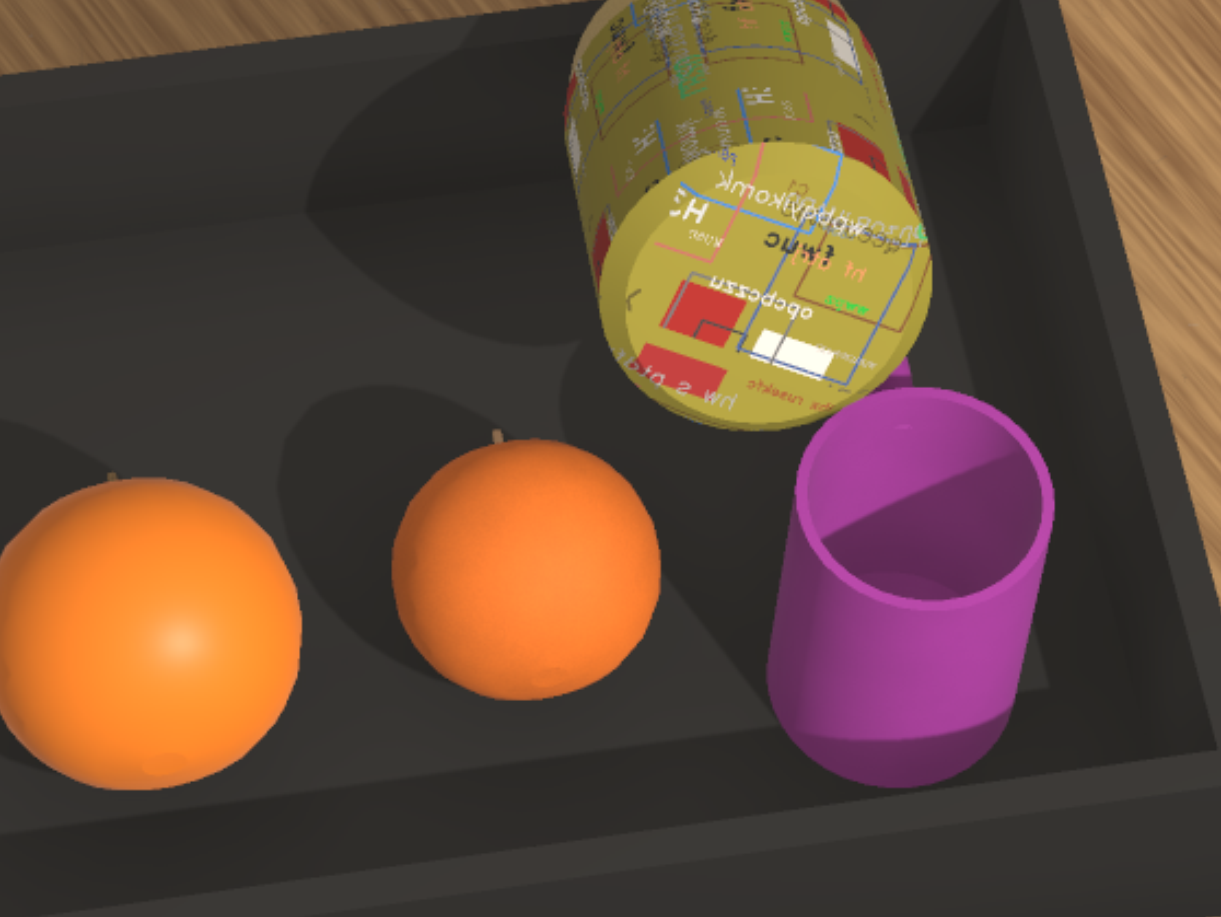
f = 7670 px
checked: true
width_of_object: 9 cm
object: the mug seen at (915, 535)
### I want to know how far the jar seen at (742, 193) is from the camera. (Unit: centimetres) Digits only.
269

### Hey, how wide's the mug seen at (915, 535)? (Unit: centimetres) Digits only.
9

